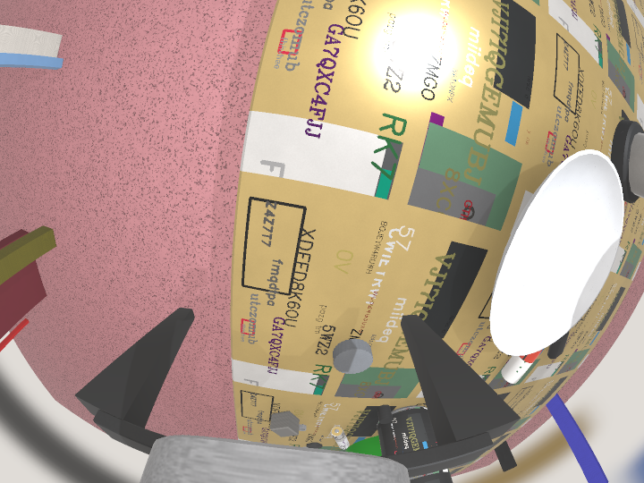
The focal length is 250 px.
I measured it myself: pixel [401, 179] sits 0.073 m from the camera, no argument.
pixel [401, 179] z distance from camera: 0.073 m
